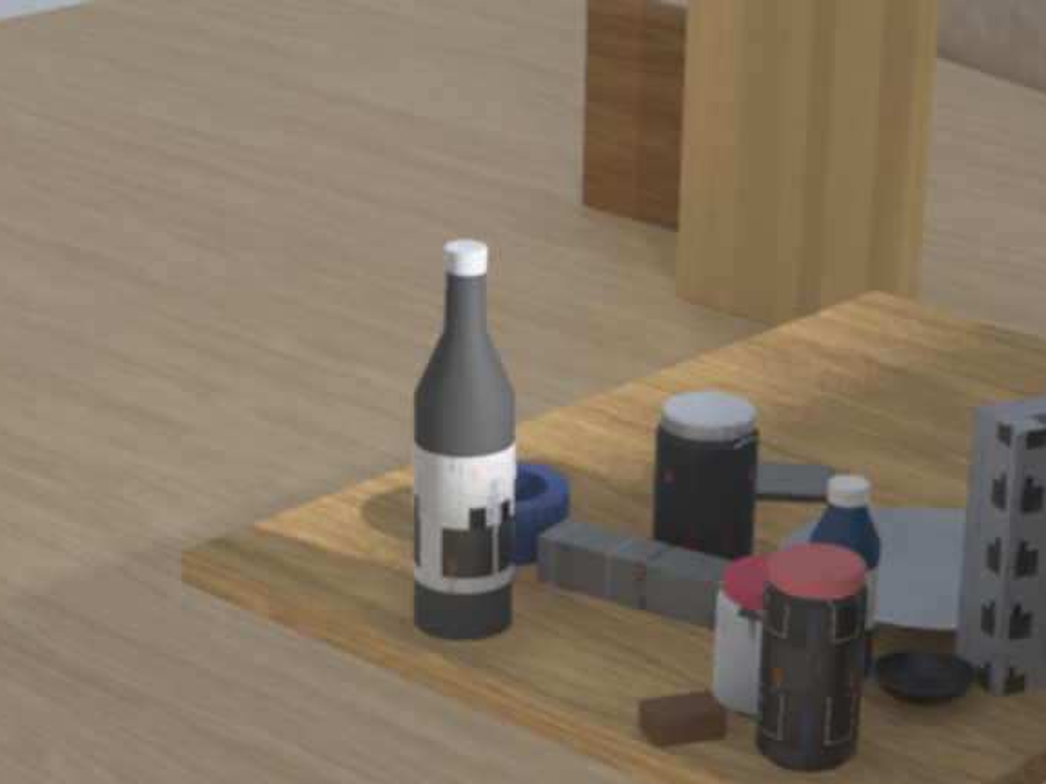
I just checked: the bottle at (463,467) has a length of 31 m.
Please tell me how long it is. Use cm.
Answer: I think there's been a mix-up: it looks like 31 centimetres, not 31 m.
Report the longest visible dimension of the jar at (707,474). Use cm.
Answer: 13 centimetres.
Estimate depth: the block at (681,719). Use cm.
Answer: 209 centimetres.
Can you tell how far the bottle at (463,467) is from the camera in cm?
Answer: 218 centimetres.
